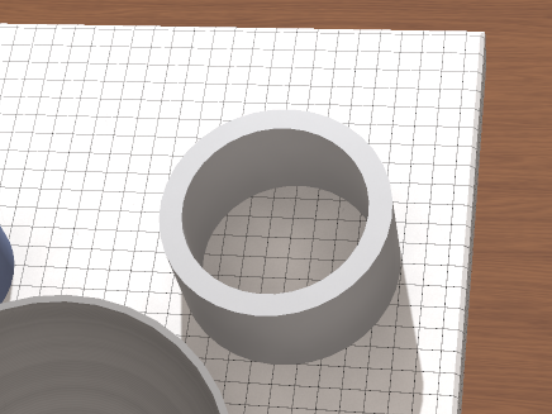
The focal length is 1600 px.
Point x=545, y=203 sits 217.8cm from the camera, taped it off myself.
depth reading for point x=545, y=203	217.8cm
